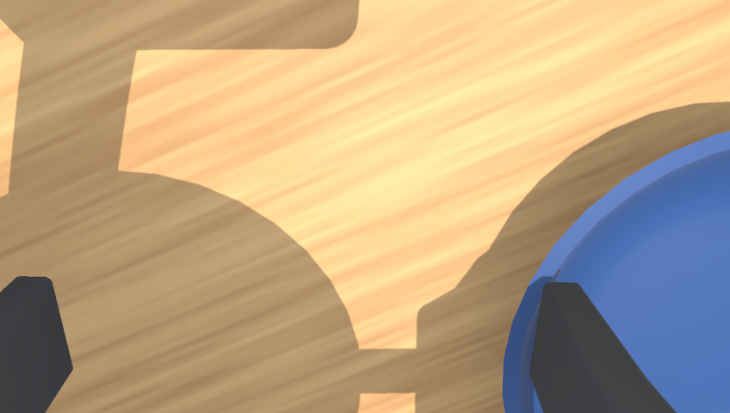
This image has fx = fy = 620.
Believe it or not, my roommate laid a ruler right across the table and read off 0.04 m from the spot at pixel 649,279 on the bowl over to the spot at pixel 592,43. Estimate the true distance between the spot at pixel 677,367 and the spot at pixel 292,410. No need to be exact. 0.07 m
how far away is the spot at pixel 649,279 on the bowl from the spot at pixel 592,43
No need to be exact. 0.04 m
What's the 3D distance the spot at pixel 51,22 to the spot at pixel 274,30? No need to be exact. 0.03 m
